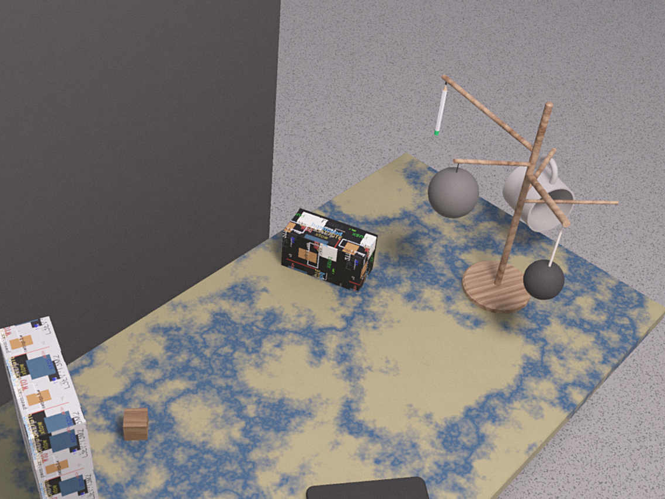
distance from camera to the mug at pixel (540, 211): 1537 millimetres.
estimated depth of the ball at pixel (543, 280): 1246 millimetres.
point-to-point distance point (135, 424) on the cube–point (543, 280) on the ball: 579 millimetres.
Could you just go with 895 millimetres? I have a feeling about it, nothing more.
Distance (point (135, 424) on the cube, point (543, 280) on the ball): 579 millimetres.
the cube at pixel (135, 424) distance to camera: 1206 millimetres.
